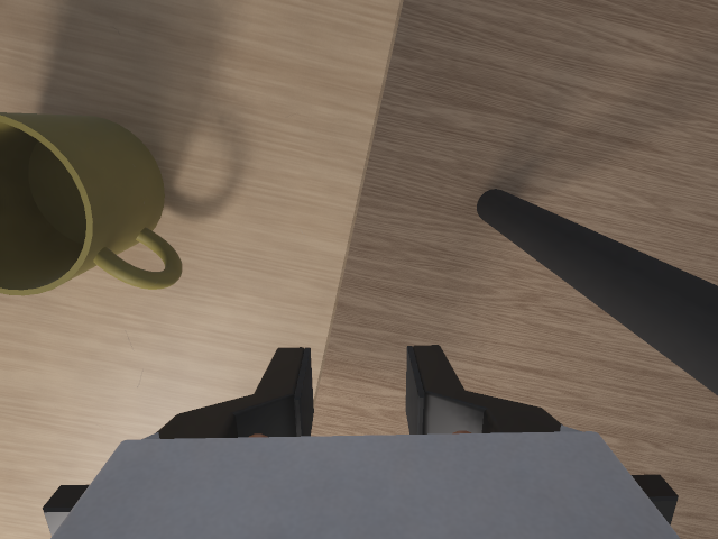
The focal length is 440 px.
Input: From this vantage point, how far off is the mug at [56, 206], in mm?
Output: ~285 mm
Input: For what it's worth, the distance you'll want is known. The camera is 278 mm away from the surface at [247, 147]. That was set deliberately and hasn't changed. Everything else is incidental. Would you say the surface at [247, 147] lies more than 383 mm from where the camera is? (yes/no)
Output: No
